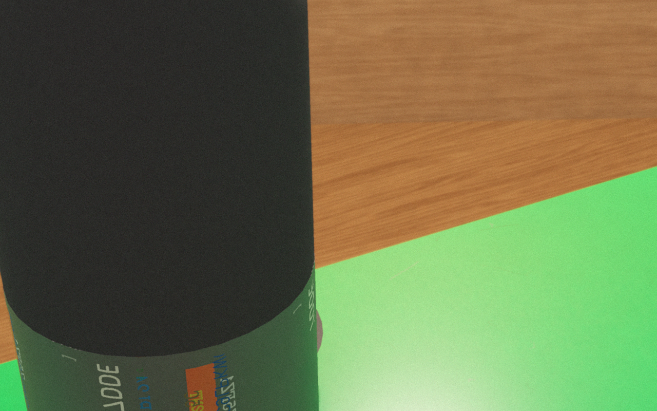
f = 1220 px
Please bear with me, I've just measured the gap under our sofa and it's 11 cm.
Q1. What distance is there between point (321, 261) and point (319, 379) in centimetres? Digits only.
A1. 164.6

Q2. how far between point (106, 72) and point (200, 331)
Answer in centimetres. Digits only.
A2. 7.6

